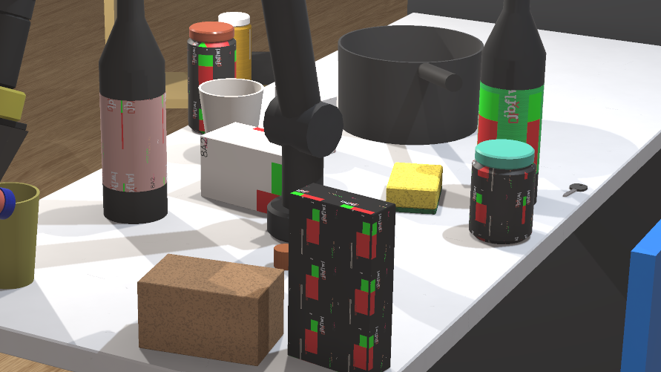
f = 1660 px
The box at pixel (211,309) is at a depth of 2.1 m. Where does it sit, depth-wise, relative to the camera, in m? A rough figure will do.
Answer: 2.1 m
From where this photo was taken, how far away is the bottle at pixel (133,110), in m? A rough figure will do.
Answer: 2.5 m
